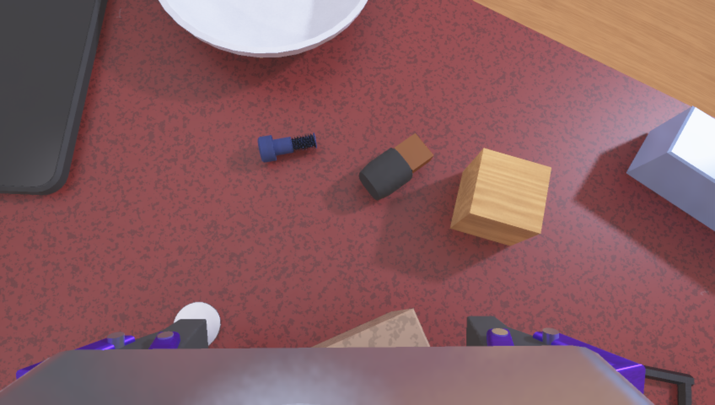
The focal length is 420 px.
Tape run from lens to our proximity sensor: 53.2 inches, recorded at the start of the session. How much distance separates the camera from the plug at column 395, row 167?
7.6 inches.
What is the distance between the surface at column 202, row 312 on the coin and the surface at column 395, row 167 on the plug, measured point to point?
4.2 inches.
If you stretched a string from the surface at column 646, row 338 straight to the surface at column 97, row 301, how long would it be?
9.8 inches.
